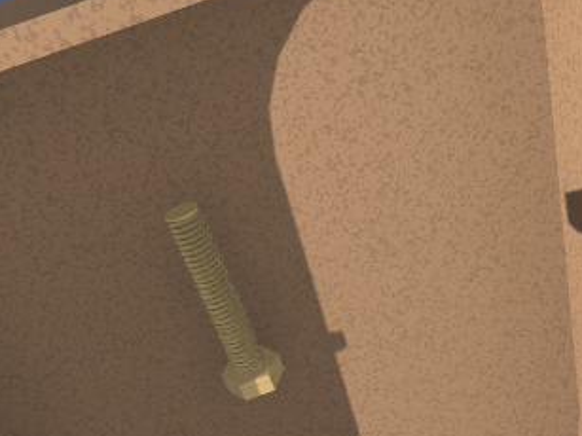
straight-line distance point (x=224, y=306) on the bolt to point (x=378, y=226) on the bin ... 50mm
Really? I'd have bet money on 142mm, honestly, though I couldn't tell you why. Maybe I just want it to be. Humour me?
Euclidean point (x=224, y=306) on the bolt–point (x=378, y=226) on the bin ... 50mm
